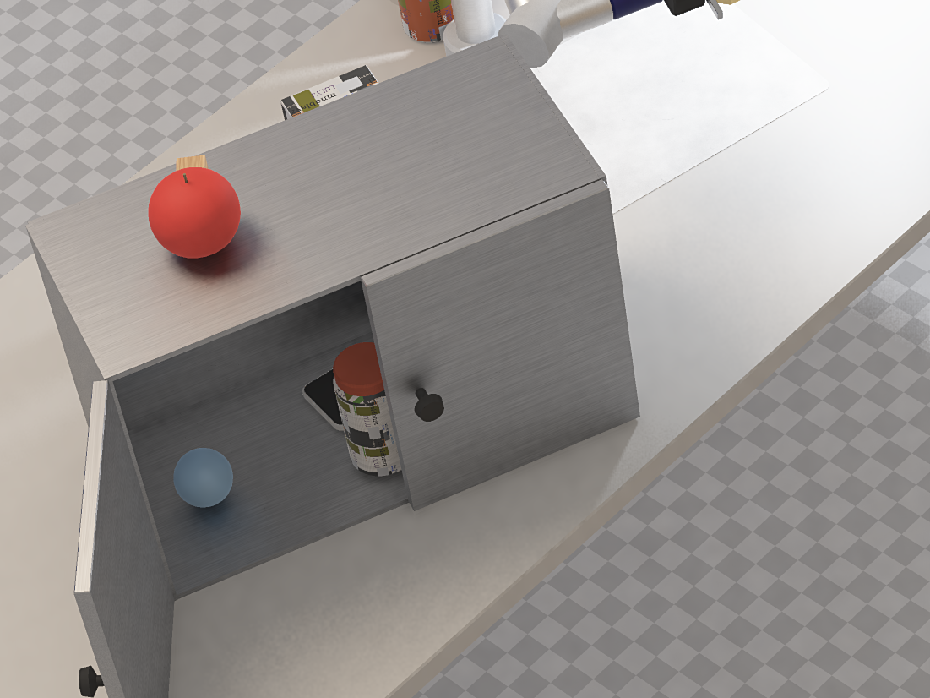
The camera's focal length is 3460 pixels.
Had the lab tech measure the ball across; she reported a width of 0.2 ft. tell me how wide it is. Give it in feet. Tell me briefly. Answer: No need to estimate: it's 0.2 ft.
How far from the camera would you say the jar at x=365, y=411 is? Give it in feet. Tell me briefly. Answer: 11.5 ft.
